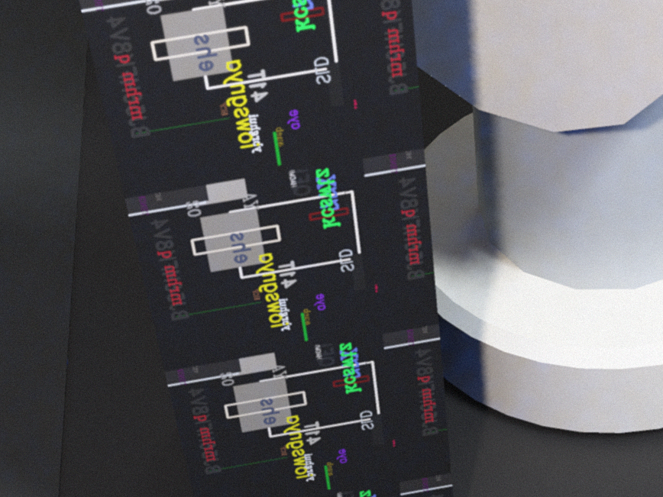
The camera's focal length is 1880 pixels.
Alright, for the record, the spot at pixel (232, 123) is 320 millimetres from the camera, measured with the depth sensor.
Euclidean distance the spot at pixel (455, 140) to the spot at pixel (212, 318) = 130 millimetres
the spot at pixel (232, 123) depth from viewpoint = 320 millimetres
